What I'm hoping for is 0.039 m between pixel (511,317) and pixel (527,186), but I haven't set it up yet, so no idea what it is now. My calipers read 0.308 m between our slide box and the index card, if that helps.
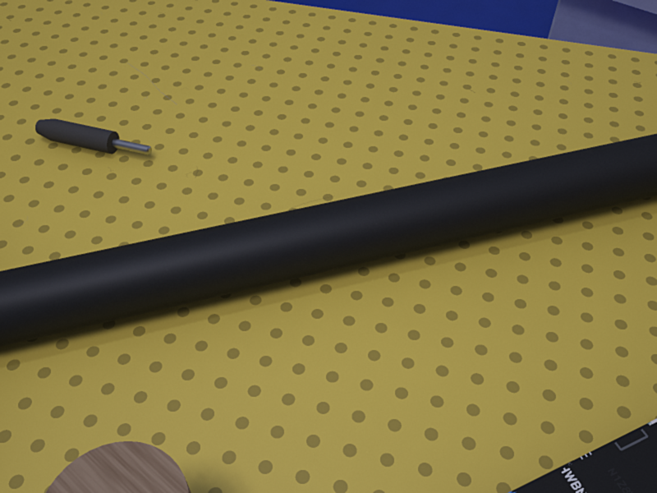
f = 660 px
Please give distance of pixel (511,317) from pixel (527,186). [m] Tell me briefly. The direct distance between pixel (511,317) and pixel (527,186) works out to 0.049 m.
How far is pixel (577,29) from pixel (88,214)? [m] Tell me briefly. A string stretched from pixel (577,29) to pixel (88,214) would measure 1.257 m.
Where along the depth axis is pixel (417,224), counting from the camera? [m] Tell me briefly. Pixel (417,224) is at a depth of 0.235 m.
